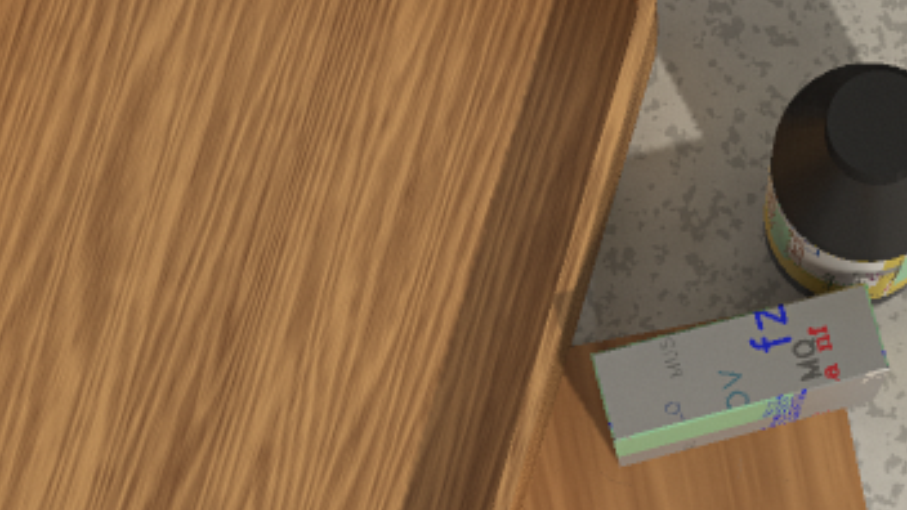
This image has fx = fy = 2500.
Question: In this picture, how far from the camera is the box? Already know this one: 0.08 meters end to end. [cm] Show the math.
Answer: Physical size ≈ 8.0 cm (from the question)
Edge pixels: (607, 409), (879, 338)
Size in pixels = sqrt((879 - 607)^2 + (409 - 338)^2) = 281 px
Depth = focal length * physical size / size in pixels = 2500 * 8.0 / 281 = 71.2 cm
